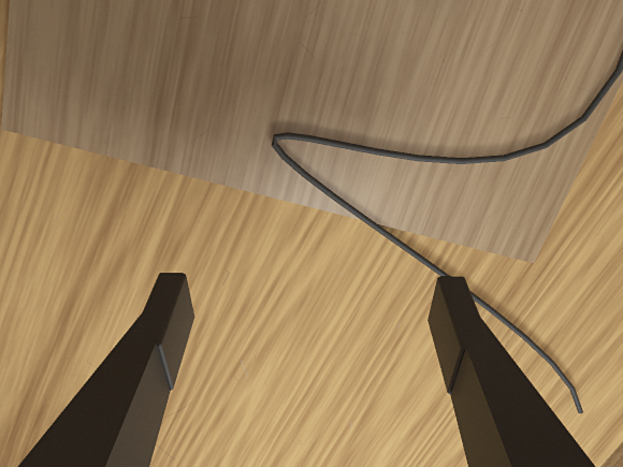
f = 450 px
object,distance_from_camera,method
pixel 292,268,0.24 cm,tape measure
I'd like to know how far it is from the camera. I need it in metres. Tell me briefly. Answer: Roughly 0.242 m. The 0.24 cm figure must have the wrong number or unit.
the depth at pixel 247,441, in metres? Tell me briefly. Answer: 0.28 m from the camera.
